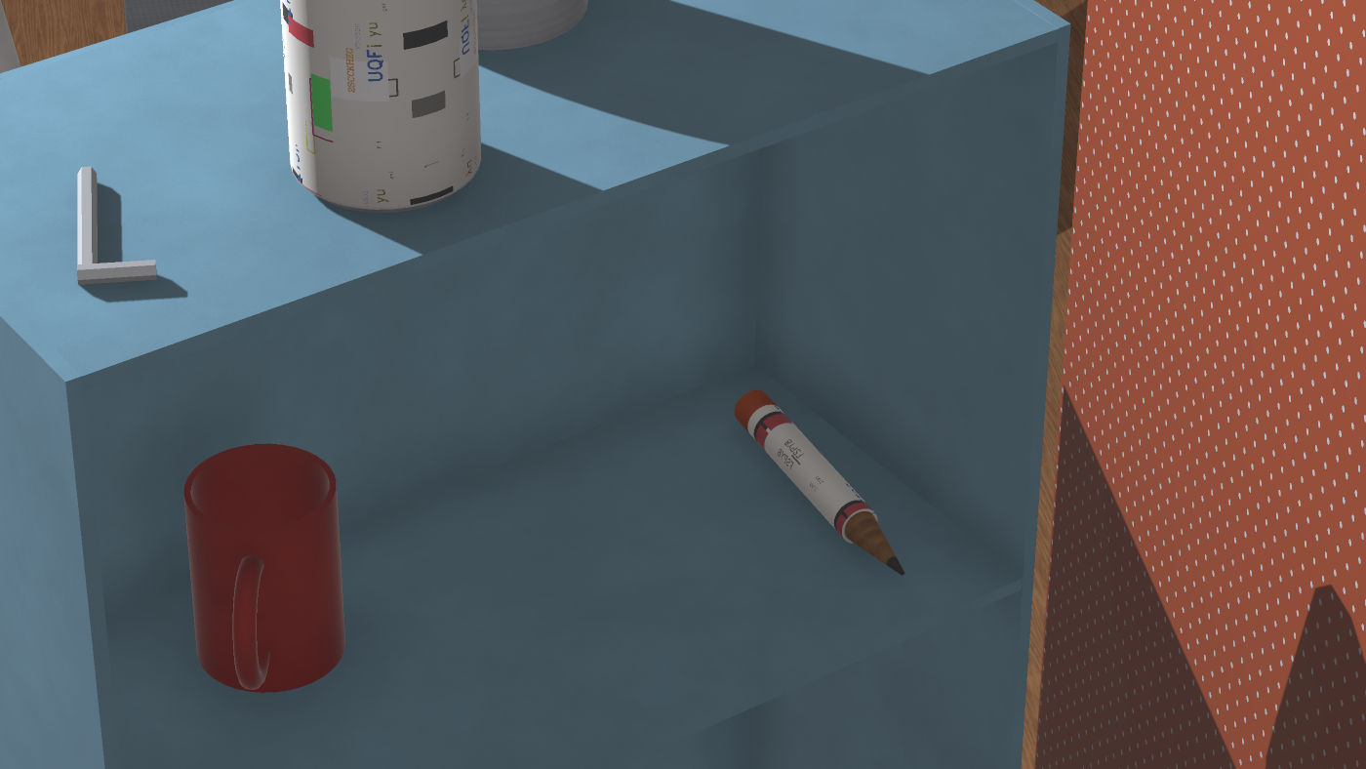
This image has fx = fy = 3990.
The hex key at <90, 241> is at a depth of 4.9ft.
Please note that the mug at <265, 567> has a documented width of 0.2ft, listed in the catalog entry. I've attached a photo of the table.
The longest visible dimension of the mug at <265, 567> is 0.3ft.
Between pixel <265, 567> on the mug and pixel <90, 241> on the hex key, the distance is 0.8ft.
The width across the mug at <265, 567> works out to 0.2ft.
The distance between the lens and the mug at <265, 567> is 5.3ft.
